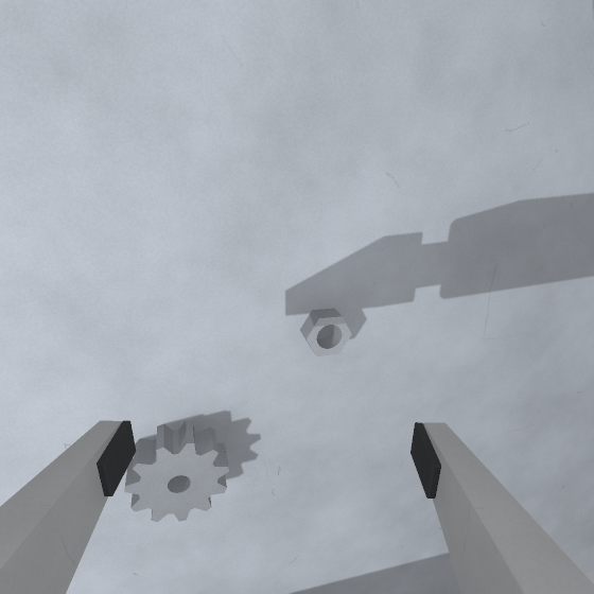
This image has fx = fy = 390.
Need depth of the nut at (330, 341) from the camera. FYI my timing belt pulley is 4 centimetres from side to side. The camera is separated from the nut at (330, 341) by 18.6 centimetres.
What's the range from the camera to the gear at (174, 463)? The camera depth at the gear at (174, 463) is 17.1 centimetres.
